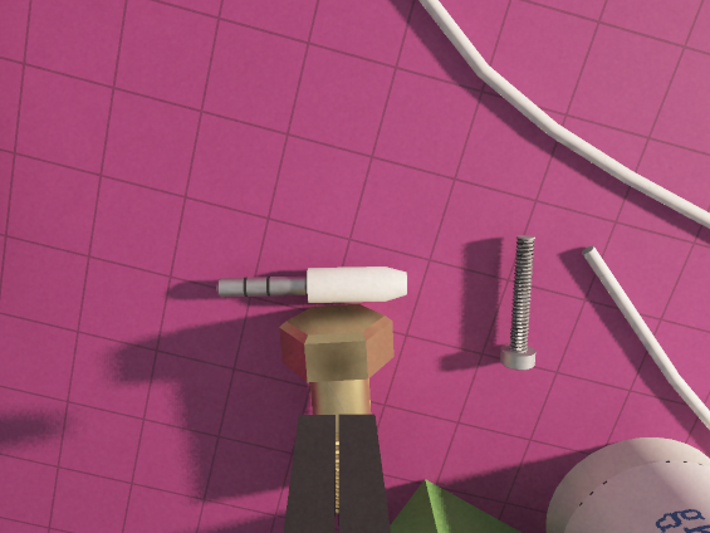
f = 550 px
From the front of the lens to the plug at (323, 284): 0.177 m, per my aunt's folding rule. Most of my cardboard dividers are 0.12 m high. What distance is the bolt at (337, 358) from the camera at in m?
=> 0.162 m
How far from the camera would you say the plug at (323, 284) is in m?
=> 0.177 m
